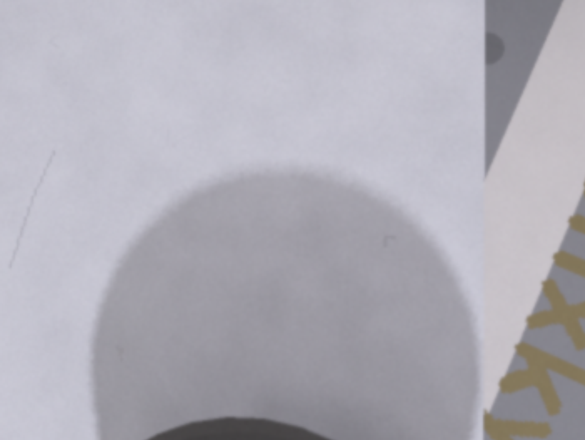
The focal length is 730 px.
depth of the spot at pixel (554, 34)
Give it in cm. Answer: 18.7
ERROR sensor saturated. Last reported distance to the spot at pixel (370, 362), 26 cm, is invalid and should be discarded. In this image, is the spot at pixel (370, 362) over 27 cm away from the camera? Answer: Nope
